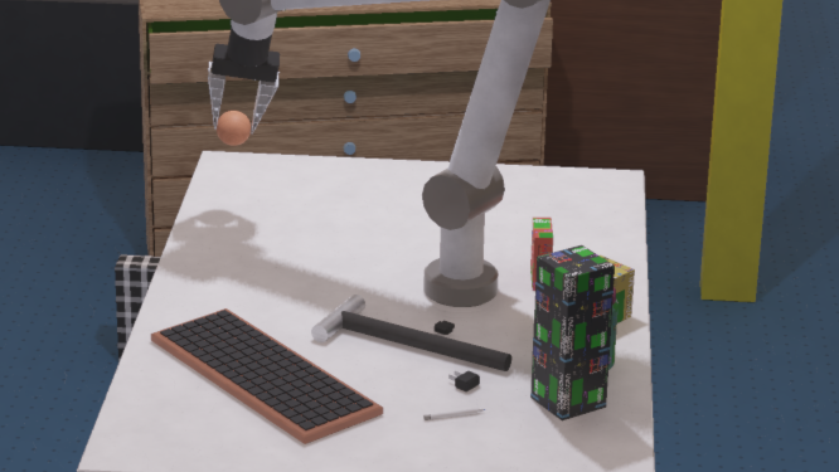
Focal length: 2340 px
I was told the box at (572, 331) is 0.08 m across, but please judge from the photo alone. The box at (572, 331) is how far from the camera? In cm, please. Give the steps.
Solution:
True size ≈ 9.9 cm
Edges: (534, 330), (610, 334)
Apparent size = sqrt((610 - 534)^2 + (334 - 330)^2) = 76 px
Distance = focal length * true size / apparent size = 2340 * 9.9 / 76 = 304.8 cm
